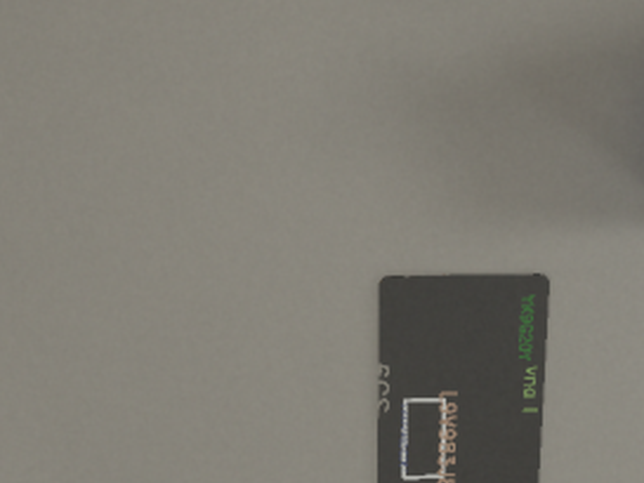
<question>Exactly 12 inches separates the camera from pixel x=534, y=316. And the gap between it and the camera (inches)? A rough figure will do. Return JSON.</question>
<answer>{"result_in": 12}</answer>
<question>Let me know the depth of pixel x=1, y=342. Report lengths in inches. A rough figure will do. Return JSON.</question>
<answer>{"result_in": 13}</answer>
